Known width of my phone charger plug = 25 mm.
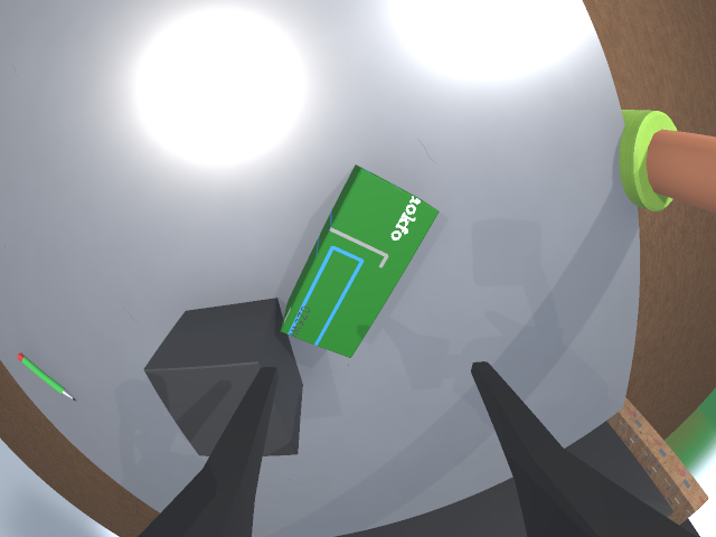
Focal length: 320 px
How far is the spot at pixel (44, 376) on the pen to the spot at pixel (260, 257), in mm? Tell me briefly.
It comes to 318 mm.
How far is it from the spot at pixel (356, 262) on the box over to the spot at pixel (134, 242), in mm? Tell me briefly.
~159 mm
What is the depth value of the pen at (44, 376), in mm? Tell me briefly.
Roughly 219 mm from the viewpoint.
